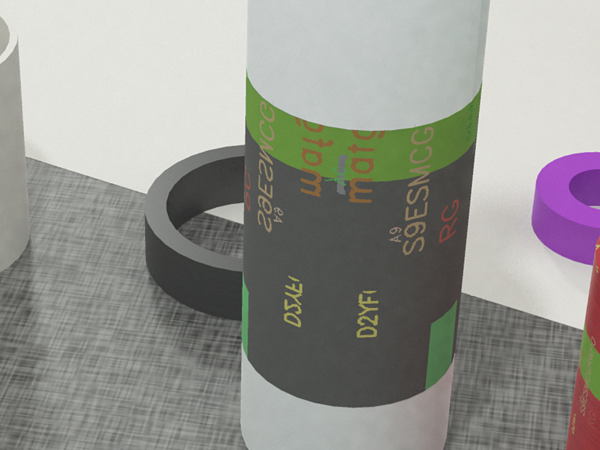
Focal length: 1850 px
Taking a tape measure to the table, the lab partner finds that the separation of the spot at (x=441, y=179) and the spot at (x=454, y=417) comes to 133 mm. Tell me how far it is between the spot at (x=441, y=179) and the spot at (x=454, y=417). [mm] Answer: 133
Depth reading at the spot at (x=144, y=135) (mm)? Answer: 842
